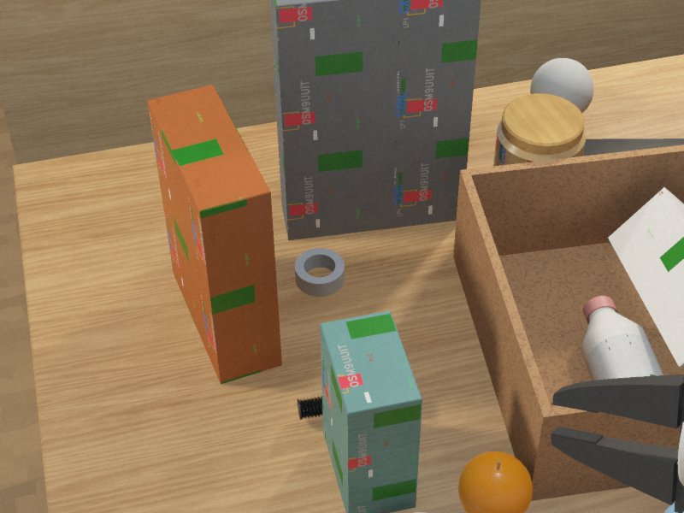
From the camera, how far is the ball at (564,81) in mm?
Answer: 1396mm
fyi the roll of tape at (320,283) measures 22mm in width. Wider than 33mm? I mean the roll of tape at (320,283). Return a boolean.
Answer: false
